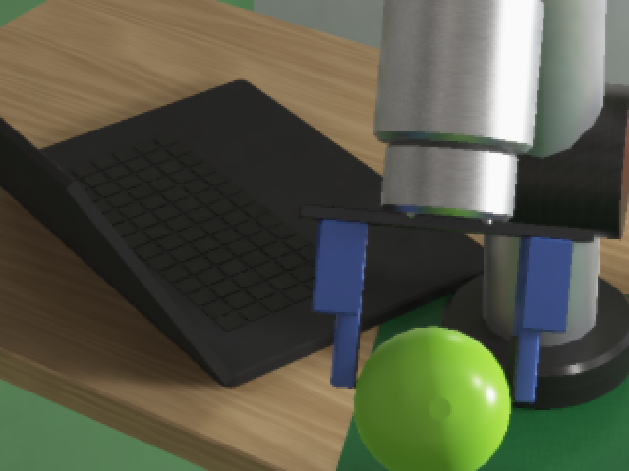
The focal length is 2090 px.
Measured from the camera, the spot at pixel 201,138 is 170 centimetres away.
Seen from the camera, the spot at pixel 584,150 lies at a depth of 131 centimetres.
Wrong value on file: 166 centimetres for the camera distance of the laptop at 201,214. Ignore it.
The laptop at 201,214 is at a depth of 160 centimetres.
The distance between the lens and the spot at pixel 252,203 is 161 centimetres.
